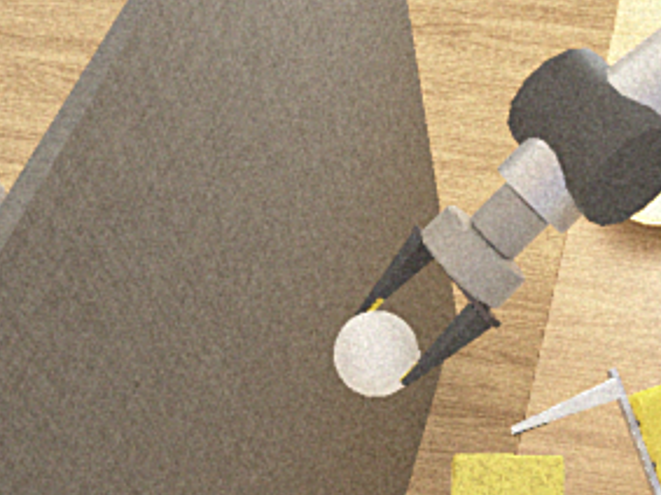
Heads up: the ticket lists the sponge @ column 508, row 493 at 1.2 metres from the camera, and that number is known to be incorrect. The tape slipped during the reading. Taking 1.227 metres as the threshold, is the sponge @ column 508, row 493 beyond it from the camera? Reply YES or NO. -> NO
